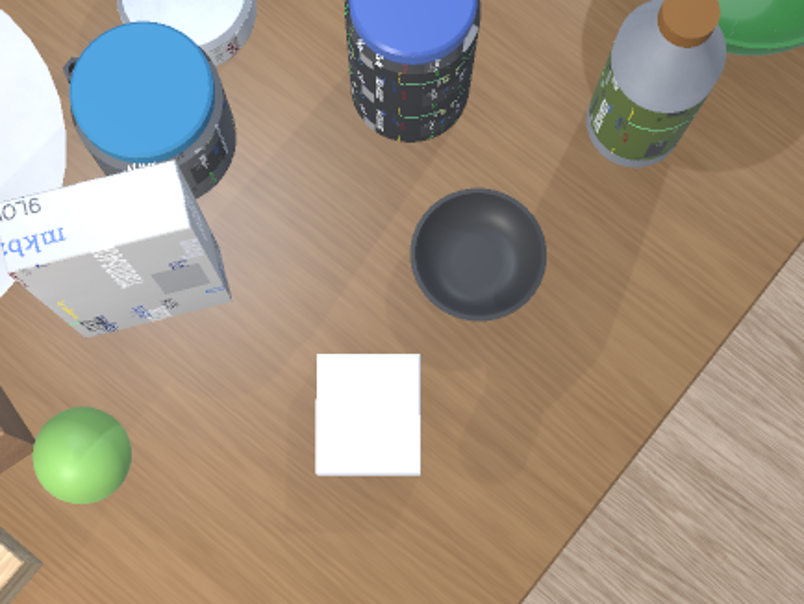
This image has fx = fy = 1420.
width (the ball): 2 inches
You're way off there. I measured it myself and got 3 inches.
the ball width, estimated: 3 inches
